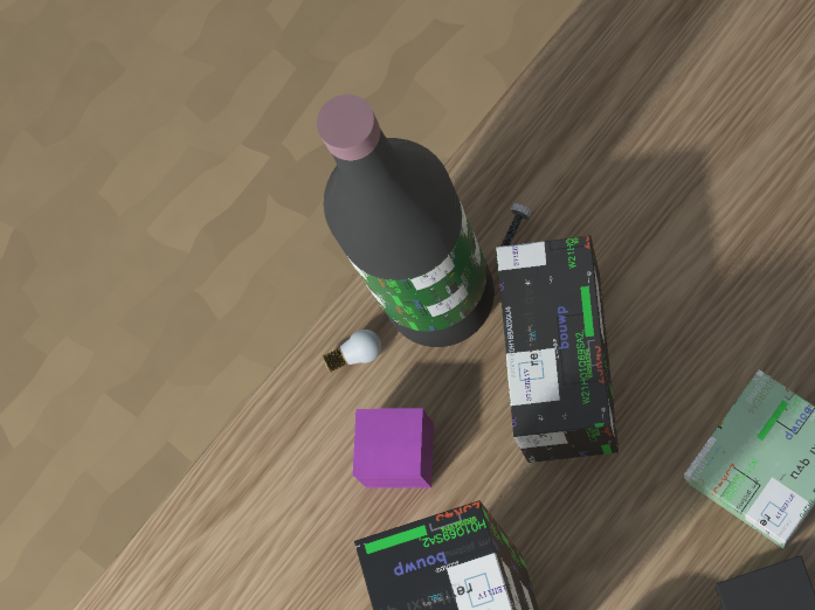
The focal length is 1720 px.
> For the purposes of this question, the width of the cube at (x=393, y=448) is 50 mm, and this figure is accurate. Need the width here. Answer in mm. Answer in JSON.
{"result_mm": 50}
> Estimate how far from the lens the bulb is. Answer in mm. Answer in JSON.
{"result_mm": 1149}
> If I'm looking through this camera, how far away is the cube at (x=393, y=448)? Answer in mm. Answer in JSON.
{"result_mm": 1105}
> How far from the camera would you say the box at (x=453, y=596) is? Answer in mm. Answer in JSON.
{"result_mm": 917}
